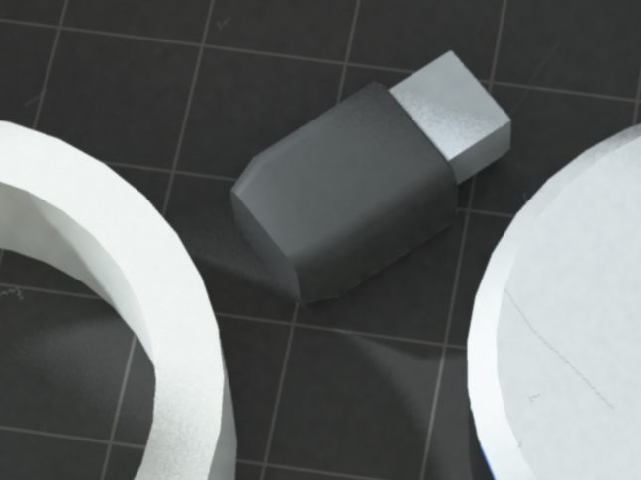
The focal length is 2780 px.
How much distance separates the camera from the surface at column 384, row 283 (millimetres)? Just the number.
436
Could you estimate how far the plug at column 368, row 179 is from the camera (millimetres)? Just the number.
424
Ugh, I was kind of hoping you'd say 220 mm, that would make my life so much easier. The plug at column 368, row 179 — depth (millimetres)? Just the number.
424
